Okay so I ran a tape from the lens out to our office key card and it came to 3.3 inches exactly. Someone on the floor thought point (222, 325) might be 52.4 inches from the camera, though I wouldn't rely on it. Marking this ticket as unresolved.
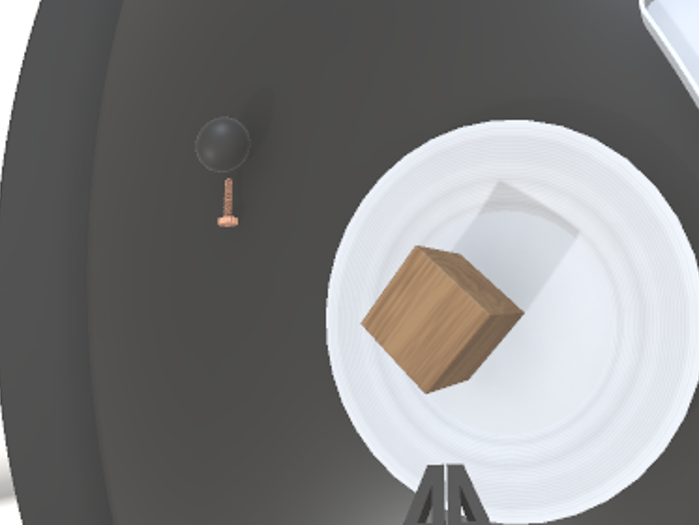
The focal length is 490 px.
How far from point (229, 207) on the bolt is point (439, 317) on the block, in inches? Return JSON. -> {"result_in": 8.3}
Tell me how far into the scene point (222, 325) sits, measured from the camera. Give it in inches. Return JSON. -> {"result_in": 14.2}
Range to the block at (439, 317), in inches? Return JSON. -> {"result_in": 7.7}
